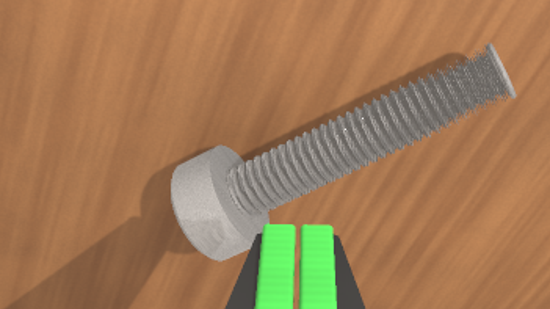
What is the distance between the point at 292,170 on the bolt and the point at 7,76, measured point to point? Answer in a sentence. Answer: The Euclidean distance from the point at 292,170 on the bolt to the point at 7,76 measures 8.4cm.
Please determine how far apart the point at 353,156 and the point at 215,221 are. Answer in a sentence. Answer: The segment joining the point at 353,156 and the point at 215,221 has a length of 4cm.
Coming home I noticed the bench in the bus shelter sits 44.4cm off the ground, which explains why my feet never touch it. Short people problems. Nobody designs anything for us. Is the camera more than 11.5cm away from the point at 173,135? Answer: yes
